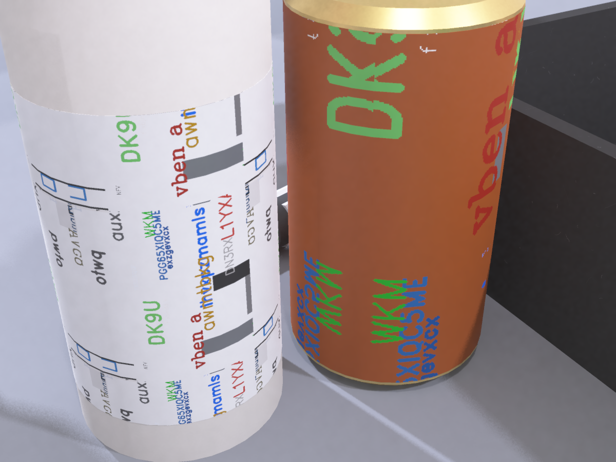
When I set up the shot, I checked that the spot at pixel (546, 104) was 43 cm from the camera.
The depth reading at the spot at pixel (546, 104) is 43 cm.
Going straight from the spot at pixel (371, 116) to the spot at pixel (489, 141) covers 4 cm.
